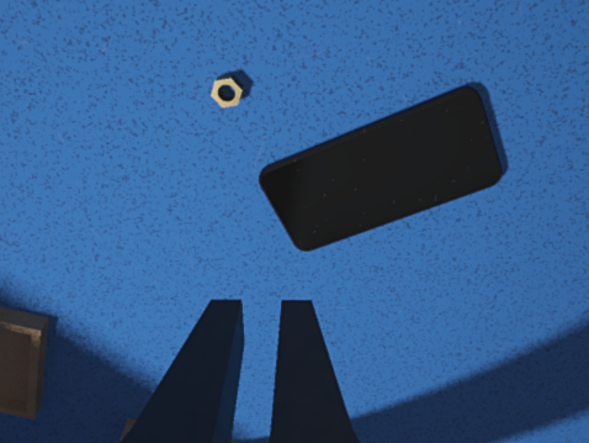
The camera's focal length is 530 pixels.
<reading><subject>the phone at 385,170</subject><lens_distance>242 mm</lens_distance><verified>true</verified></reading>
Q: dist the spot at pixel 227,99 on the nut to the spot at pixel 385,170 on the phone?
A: 78 mm.
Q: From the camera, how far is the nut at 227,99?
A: 230 mm.
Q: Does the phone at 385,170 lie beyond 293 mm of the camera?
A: No.
